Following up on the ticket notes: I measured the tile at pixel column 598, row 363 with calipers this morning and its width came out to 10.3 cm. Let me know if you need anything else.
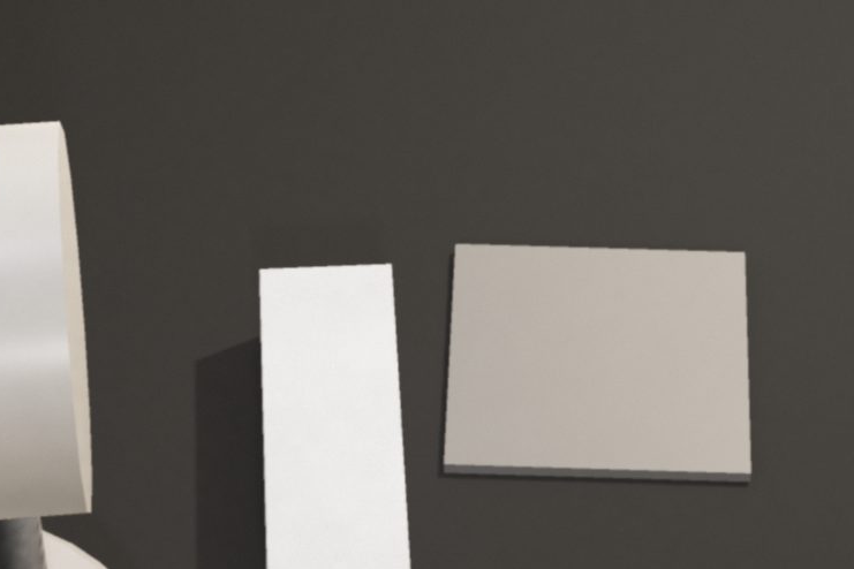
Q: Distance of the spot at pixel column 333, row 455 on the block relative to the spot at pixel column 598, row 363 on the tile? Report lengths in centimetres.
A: 11.5 cm
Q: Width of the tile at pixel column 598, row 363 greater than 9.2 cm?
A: yes
